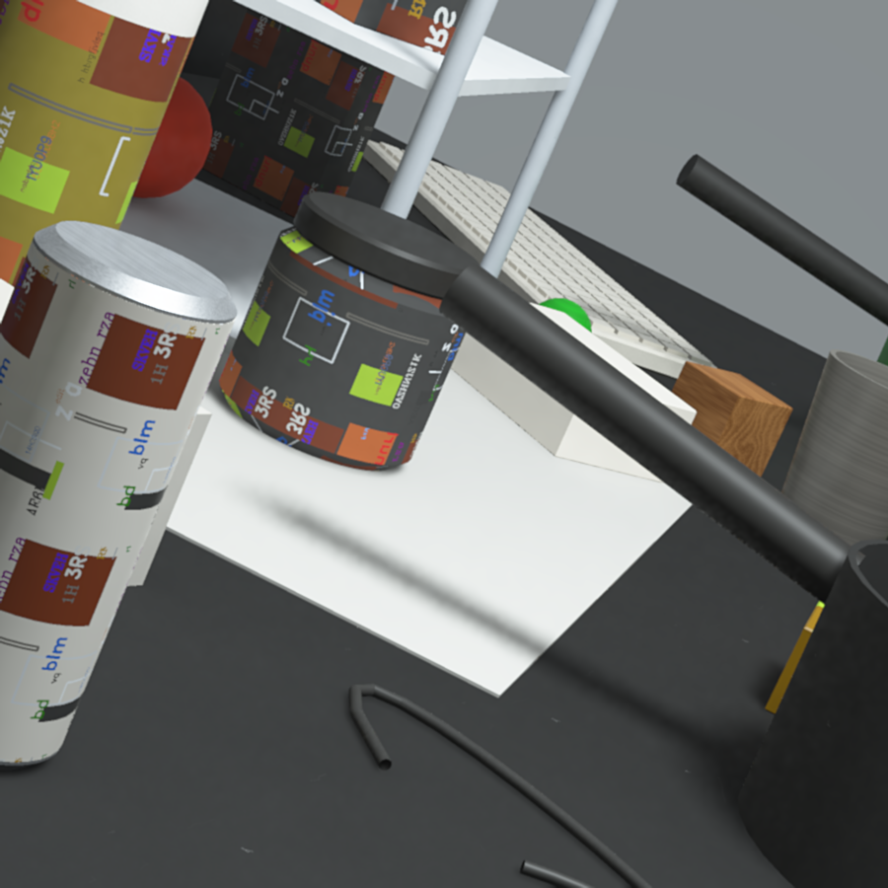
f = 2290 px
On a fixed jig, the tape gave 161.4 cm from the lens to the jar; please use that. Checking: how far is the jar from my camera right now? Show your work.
Depth ≈ 161.4 cm (given)
So the depth is 161.4 cm.
